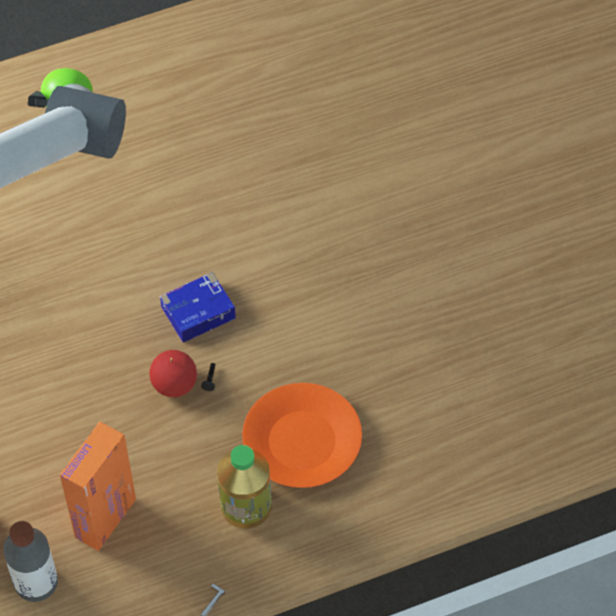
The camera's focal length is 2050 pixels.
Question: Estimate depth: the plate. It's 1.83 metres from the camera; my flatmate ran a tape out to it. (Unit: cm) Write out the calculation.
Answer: Distance from the camera = 183.0 cm, as given
Answer: 183.0 cm
